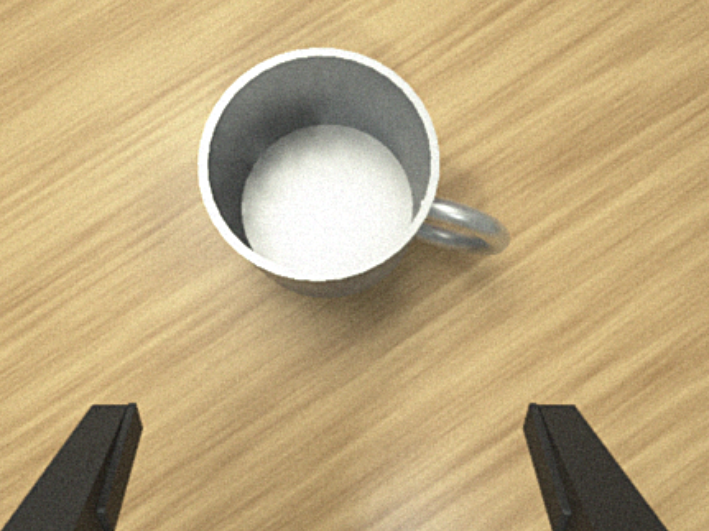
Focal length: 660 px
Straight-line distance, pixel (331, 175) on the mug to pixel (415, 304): 76 millimetres.
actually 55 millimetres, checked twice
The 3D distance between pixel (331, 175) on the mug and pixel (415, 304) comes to 55 millimetres.
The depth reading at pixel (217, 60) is 244 millimetres.
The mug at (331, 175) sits 235 millimetres from the camera.
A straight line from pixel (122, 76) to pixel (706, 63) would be 219 millimetres long.
